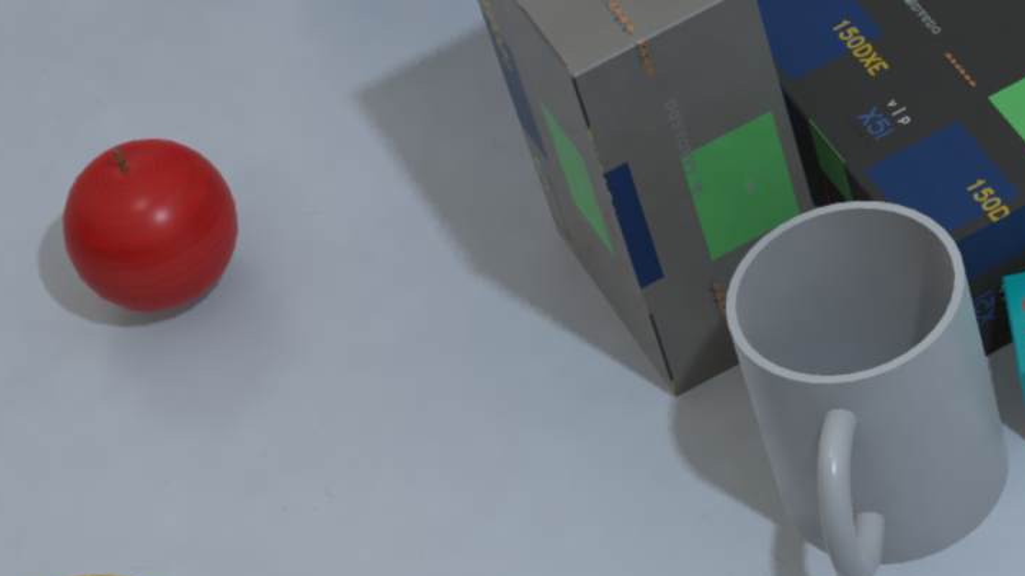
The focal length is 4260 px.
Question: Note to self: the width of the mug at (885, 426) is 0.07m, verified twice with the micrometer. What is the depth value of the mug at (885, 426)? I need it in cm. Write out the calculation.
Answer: Actual span = 7.0 cm (your figure)
Edge pixels: (758, 422), (984, 352)
Span in pixels = √((984 - 758)² + (422 - 352)²) = 237 px
Distance = focal length · actual span / span in pixels = 4260 · 7.0 / 237 = 125.8 cm
